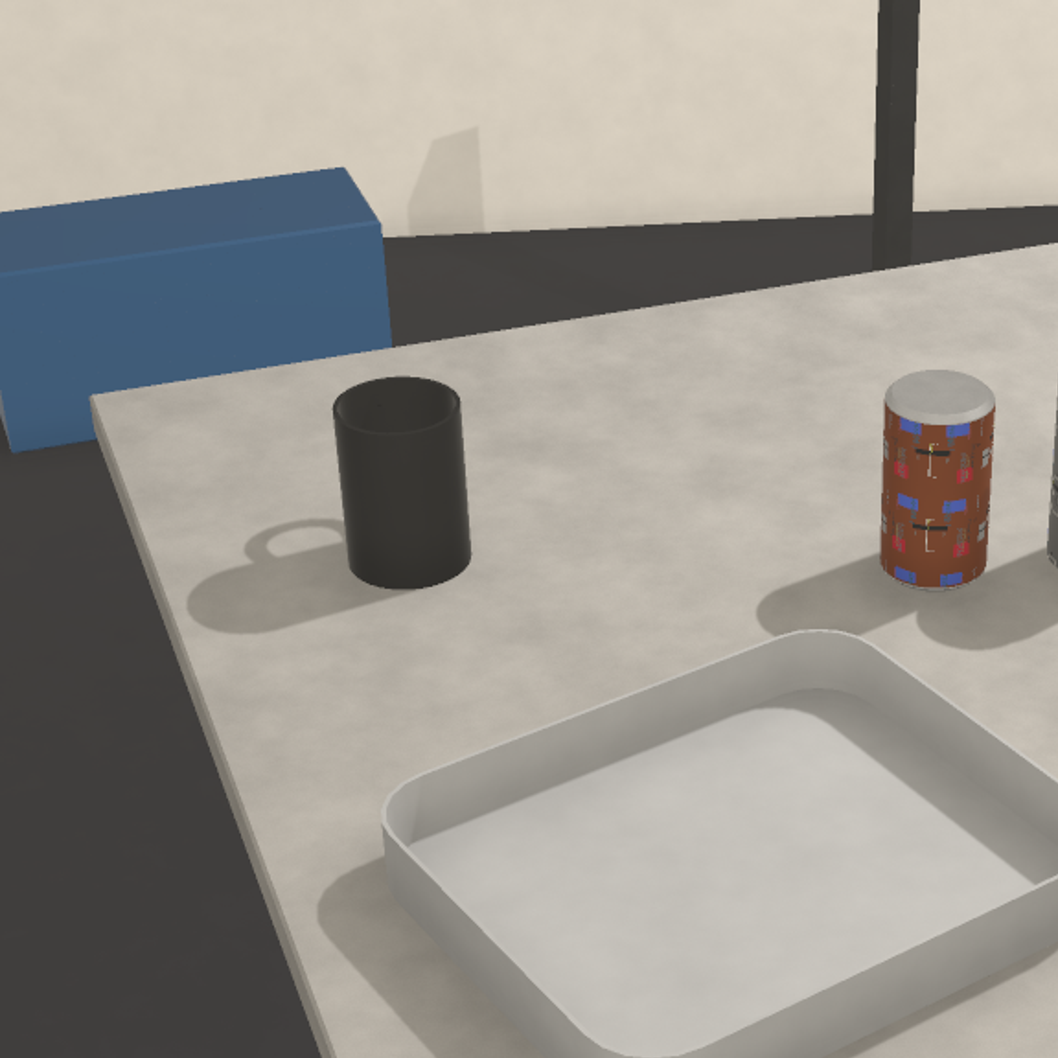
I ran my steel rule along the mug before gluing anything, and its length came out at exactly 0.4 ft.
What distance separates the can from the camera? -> 4.7 ft
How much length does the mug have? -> 0.4 ft
